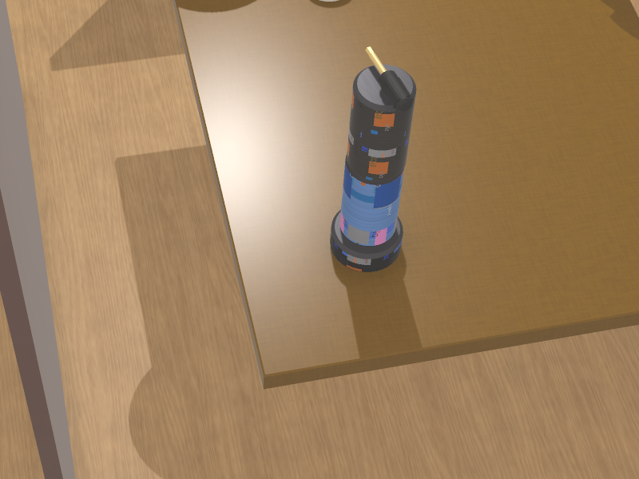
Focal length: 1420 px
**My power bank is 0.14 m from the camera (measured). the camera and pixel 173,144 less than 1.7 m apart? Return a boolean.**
False

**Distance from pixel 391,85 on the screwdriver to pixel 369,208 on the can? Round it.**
I get 0.2 m.

